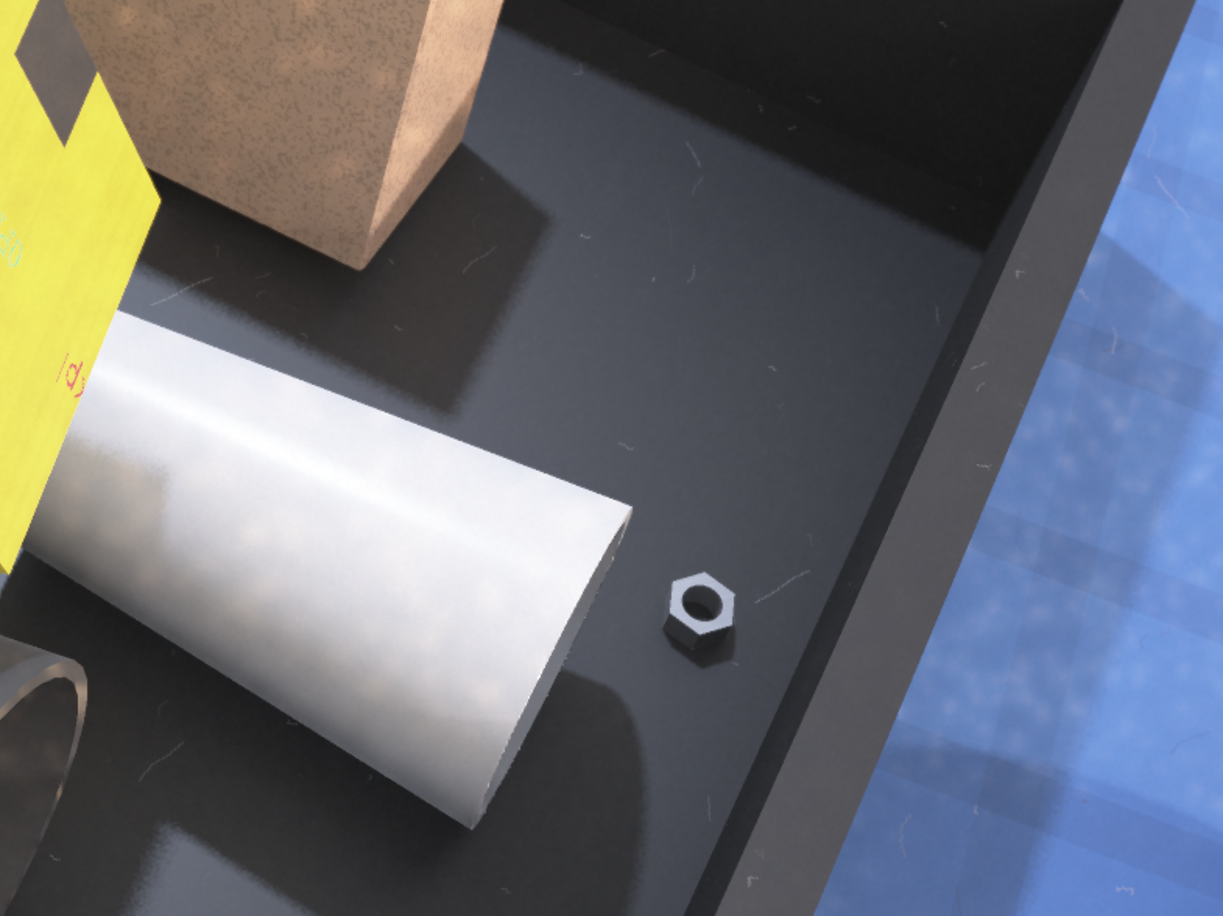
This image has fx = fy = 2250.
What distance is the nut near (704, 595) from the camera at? The nut near (704, 595) sits about 45.8 cm away.
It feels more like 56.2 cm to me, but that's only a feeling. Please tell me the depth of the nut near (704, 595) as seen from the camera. Approximately 45.8 cm.
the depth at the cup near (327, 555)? I'd say 38.4 cm.
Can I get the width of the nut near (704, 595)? Somewhere near 1.4 cm.
